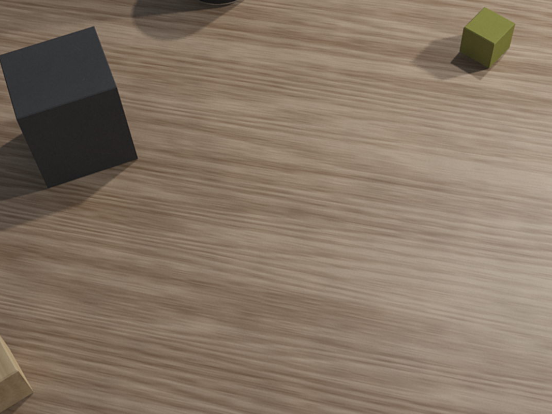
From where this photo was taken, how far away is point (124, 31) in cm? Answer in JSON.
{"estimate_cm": 89}
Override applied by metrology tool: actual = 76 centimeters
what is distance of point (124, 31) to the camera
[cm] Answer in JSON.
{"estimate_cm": 76}
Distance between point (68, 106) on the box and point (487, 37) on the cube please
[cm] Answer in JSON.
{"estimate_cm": 31}
